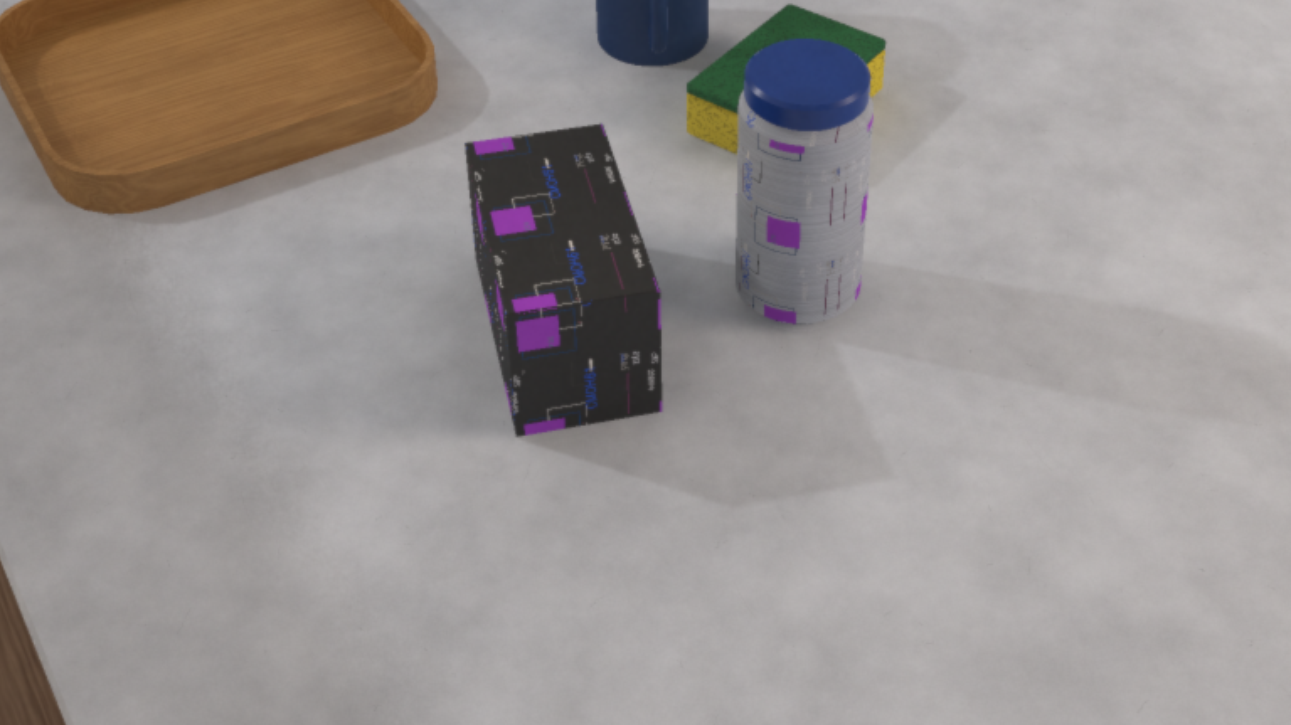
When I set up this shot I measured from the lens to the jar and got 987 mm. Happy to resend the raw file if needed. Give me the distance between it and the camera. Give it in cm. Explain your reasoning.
Distance from the camera ≈ 98.7 cm, as given
There's nothing to calculate: the depth is 98.7 cm.
